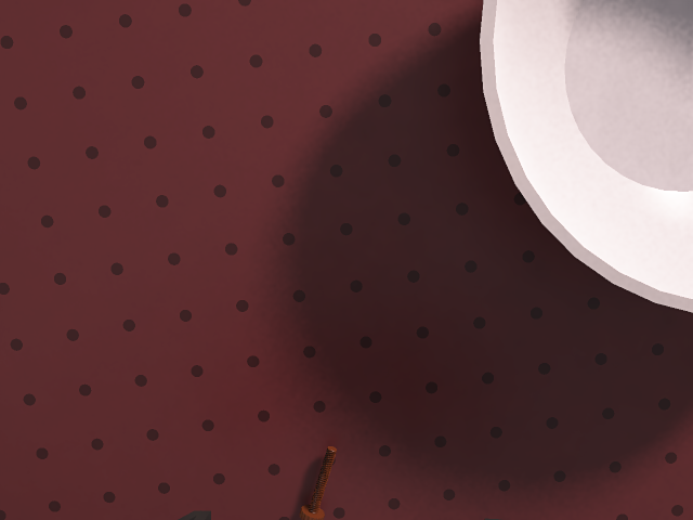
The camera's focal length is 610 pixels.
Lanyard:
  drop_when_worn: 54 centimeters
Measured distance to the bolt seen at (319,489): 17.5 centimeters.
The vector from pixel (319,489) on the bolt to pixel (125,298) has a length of 7.8 centimeters.
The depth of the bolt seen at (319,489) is 17.5 centimeters.
